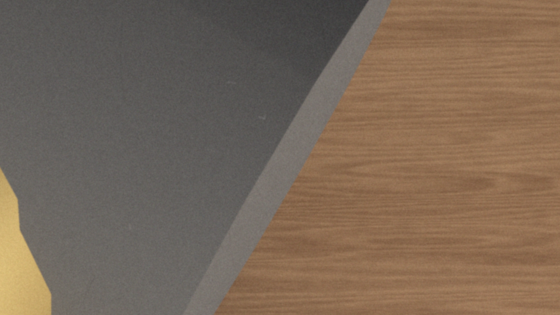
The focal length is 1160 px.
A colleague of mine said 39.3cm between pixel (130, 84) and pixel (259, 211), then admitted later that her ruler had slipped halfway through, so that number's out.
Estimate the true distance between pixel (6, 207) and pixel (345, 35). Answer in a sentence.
Going straight from pixel (6, 207) to pixel (345, 35) covers 5.2cm.
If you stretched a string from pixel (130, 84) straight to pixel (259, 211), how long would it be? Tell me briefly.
Straight-line distance, pixel (130, 84) to pixel (259, 211): 4.2cm.
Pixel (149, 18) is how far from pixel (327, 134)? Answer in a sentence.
In the real scene, pixel (327, 134) and pixel (149, 18) are separated by 137.6cm, point to point.
